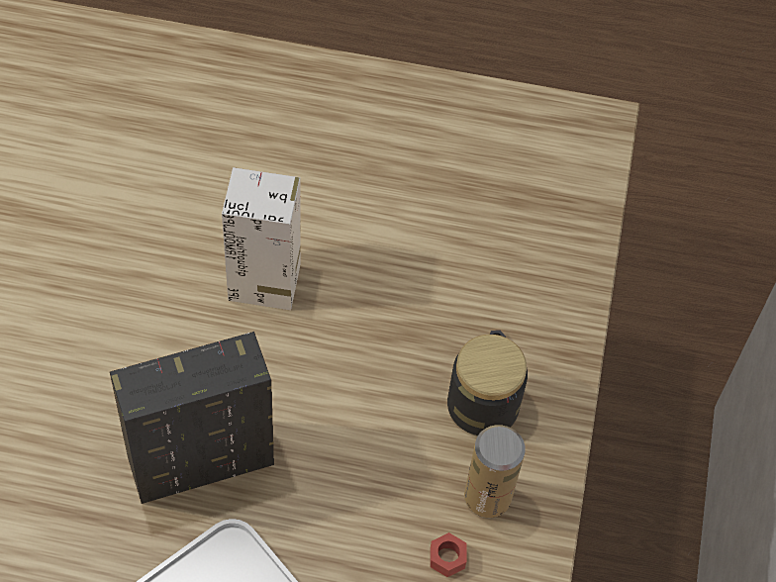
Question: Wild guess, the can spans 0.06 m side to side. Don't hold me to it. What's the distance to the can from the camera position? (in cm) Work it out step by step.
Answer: Physical size ≈ 5.0 cm
Edge pixels: (470, 465), (516, 477)
Size in the image = √((516 − 470)² + (477 − 465)²) = 48 px
Focal length ≈ 1620 px
Depth = focal length × physical size ÷ size in the image = 1620 × 5.0 ÷ 48 = 168.8 cm
